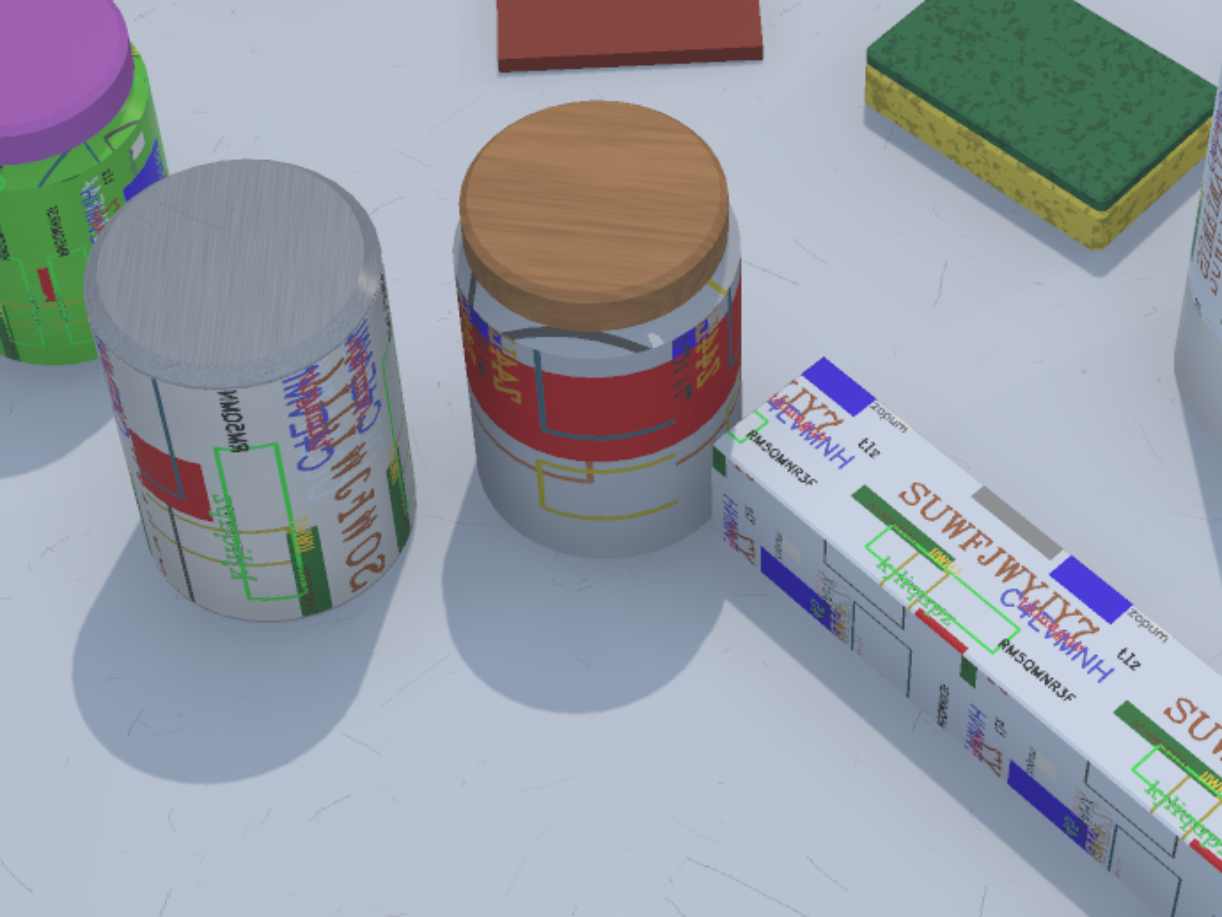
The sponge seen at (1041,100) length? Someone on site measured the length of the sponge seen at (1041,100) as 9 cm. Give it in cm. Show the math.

Actual size = 9.0 cm, as given
There's nothing to calculate: the length is 9.0 cm.
